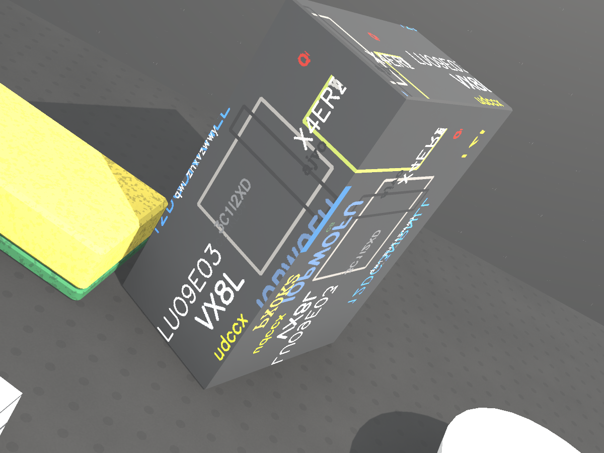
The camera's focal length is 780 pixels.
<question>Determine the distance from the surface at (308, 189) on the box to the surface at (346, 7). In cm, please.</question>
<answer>approximately 45.4 cm</answer>
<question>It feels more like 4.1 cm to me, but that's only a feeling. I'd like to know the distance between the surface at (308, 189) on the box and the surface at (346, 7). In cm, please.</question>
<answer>approximately 45.4 cm</answer>
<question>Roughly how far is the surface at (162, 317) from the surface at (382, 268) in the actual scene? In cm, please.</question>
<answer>approximately 10.8 cm</answer>
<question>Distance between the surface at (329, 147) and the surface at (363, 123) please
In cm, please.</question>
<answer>approximately 1.6 cm</answer>
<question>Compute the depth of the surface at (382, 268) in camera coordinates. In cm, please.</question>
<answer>approximately 37.8 cm</answer>
